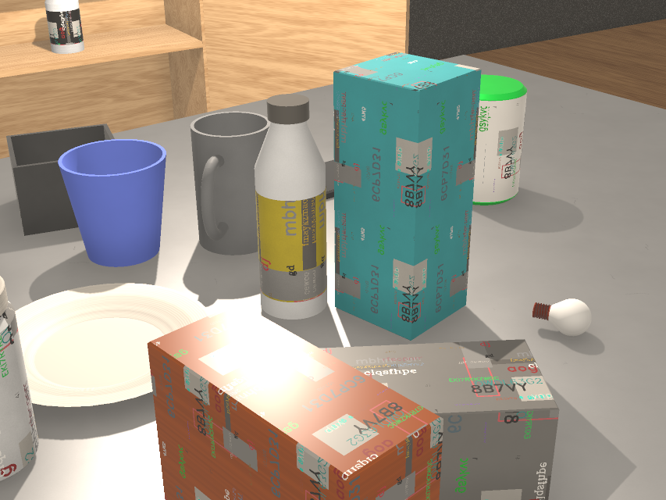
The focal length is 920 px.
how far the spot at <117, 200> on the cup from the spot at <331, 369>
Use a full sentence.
The straight-line distance between the spot at <117, 200> on the cup and the spot at <331, 369> is 47.2 cm.
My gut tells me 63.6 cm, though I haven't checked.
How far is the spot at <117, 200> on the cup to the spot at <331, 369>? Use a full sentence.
Between the spot at <117, 200> on the cup and the spot at <331, 369>, the distance is 47.2 cm.
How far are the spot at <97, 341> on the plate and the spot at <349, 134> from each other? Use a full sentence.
A string stretched from the spot at <97, 341> on the plate to the spot at <349, 134> would measure 23.4 cm.
